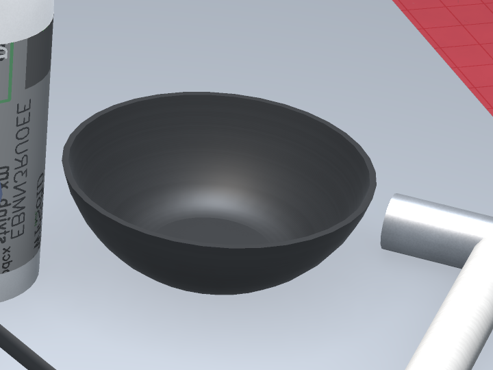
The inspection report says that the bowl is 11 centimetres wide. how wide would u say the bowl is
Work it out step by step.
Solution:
Real size ~ 11.0 cm (from the question)
So the width is 11.0 cm.
